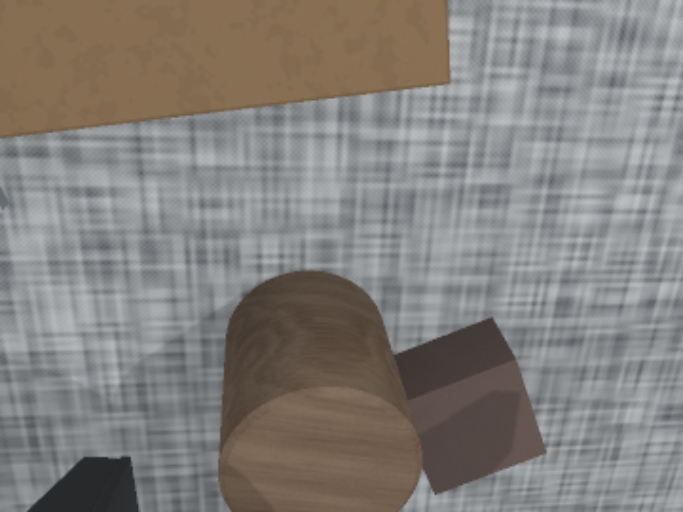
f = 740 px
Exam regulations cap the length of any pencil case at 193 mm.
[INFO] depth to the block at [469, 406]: 187 mm
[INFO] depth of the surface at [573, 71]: 174 mm
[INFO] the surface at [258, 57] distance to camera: 140 mm
